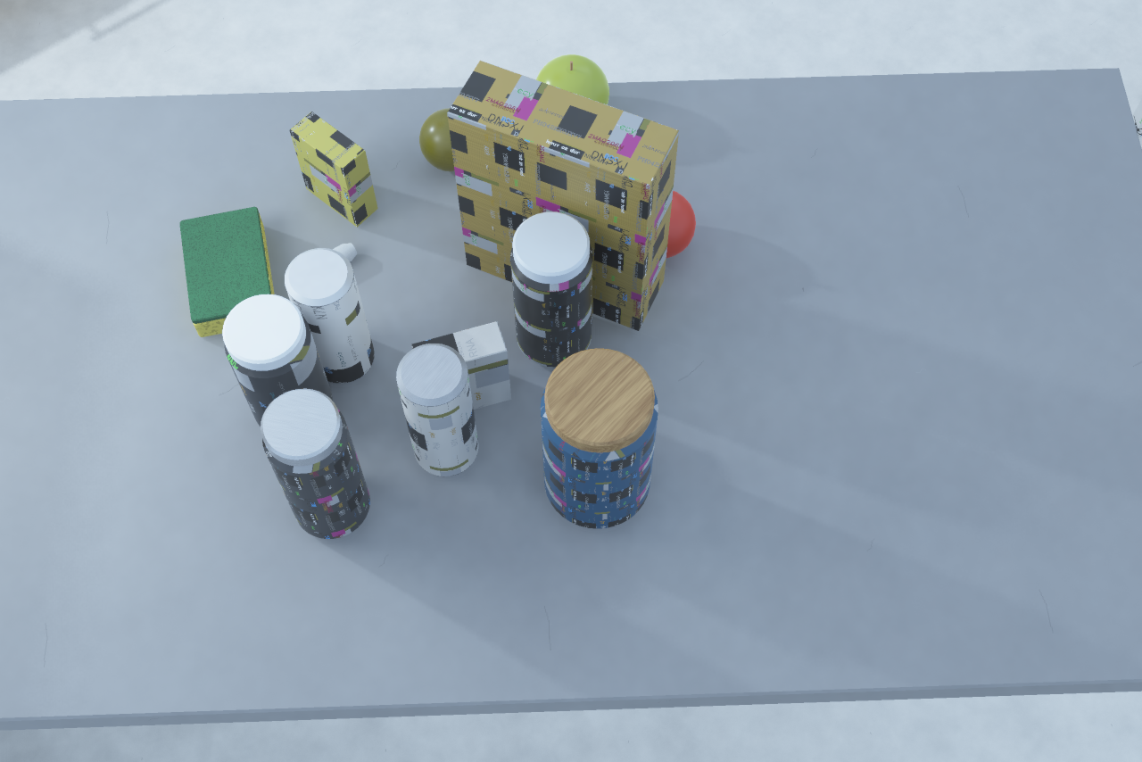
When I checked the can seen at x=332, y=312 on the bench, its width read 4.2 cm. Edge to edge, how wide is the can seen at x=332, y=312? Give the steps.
Physical size ≈ 4.2 cm (from the question)
Answer: 4.2 cm
